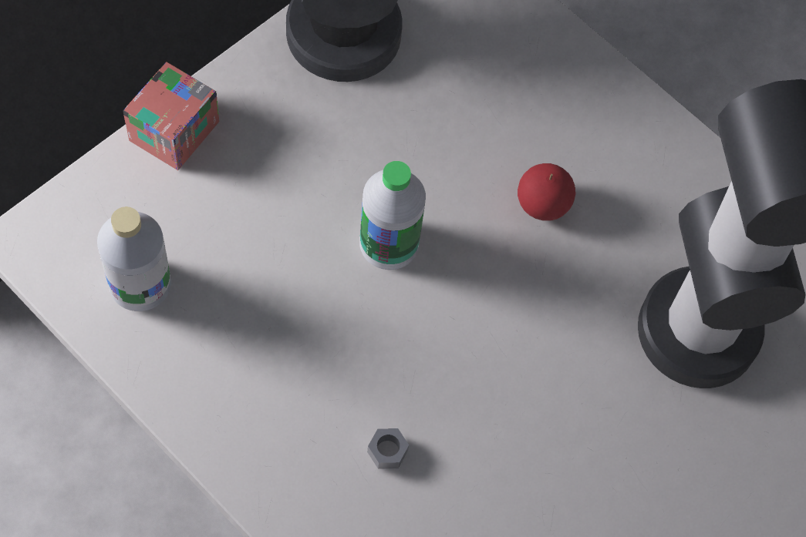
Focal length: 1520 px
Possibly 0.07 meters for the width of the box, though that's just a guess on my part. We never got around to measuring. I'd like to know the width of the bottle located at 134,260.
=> 0.07 meters
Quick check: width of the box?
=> 0.09 meters
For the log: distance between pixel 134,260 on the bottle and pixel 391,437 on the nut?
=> 0.33 meters
